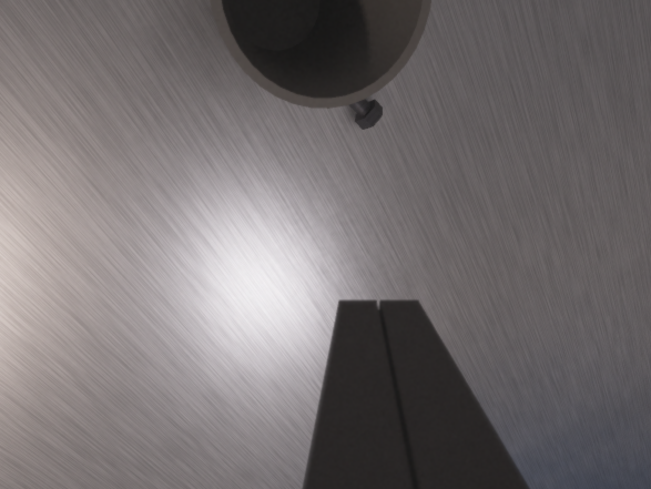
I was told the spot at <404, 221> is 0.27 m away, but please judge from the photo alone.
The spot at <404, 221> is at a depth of 0.274 m.
